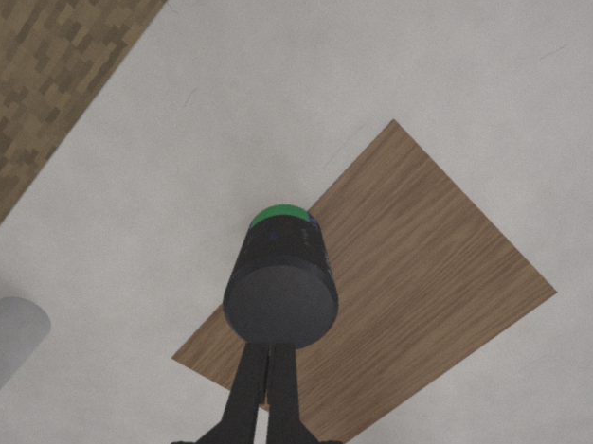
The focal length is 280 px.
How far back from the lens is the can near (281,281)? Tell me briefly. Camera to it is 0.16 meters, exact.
The depth is 0.16 meters.

